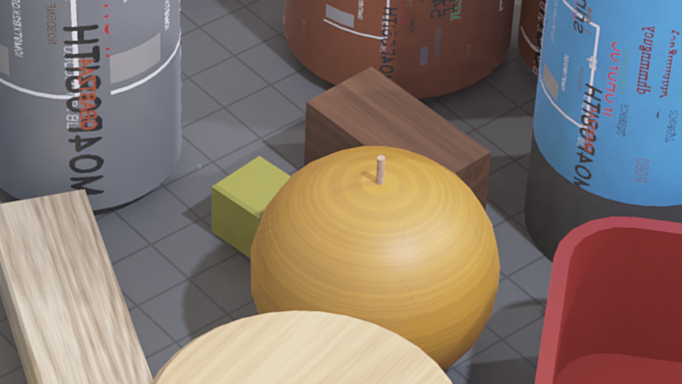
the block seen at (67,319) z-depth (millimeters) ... 844
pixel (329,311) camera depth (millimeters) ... 809
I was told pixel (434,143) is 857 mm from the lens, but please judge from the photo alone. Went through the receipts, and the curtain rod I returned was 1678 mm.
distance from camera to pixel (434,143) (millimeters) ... 897
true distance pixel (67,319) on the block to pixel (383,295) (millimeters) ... 109
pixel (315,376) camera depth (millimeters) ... 648
